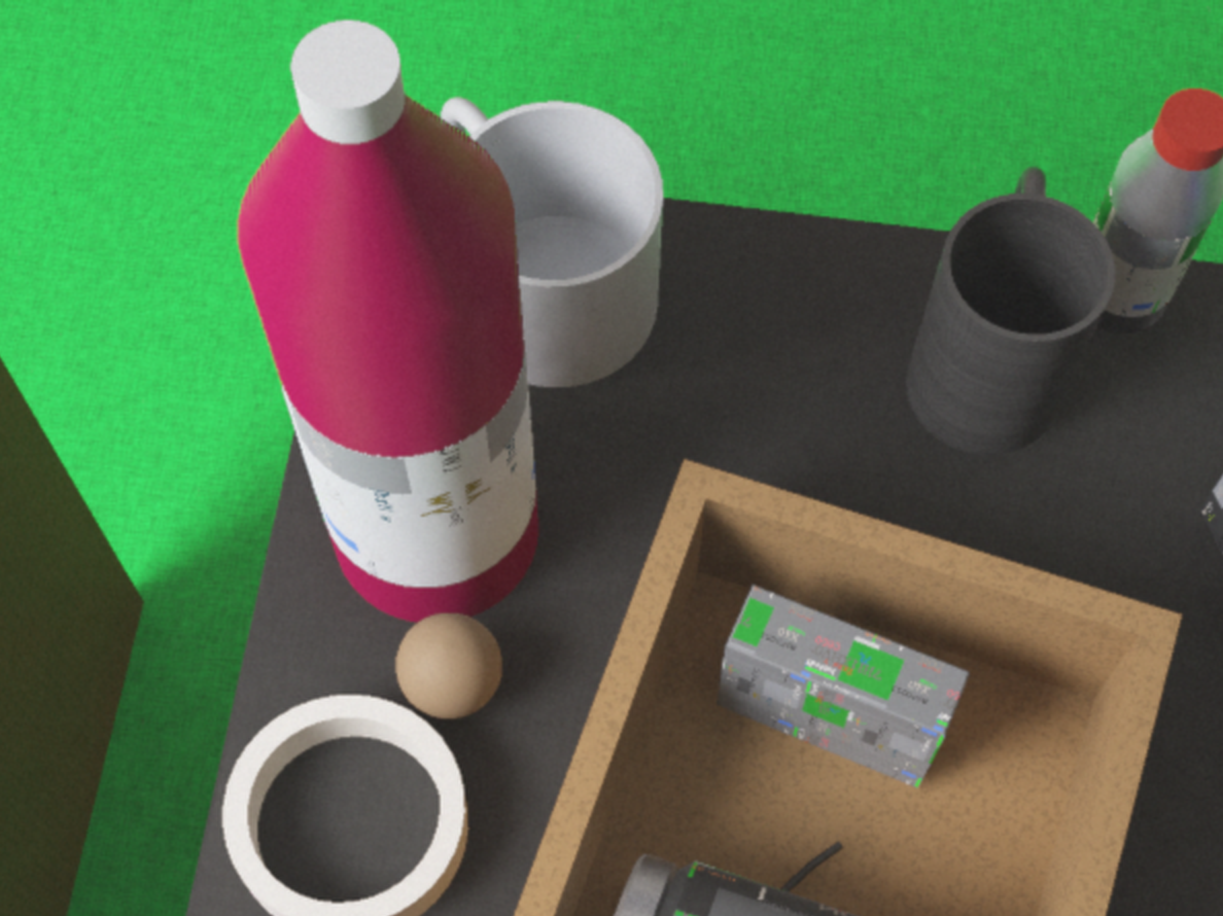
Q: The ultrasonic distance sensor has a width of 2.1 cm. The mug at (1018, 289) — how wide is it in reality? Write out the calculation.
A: Distance from the camera: about 75.9 cm
Opposite edges: (934, 279), (1086, 349)
Size in the image = sqrt((1086 - 934)^2 + (349 - 279)^2) = 167 px
Focal length: about 1910 px
True size = distance from the camera * size in the image / focal length = 75.9 * 167 / 1910 = 6.6 cm
